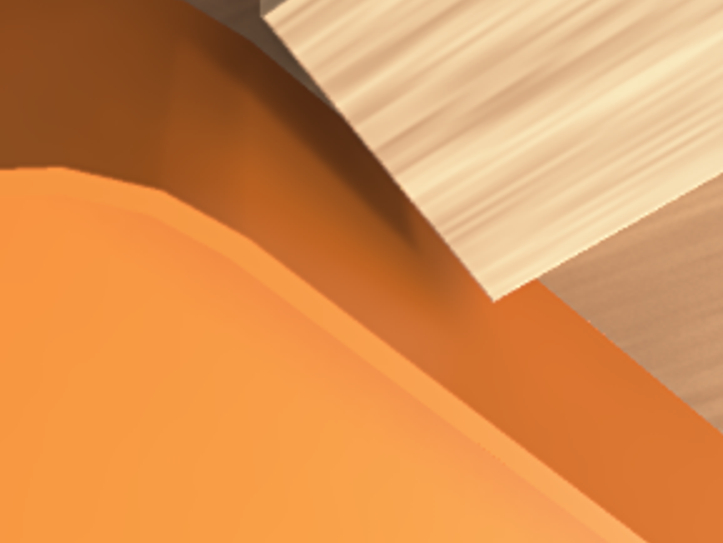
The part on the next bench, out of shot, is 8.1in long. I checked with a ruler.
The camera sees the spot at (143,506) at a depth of 9.5in.
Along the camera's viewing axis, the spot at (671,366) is 9.2in out.
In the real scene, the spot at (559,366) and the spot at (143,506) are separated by 3.4in, point to point.
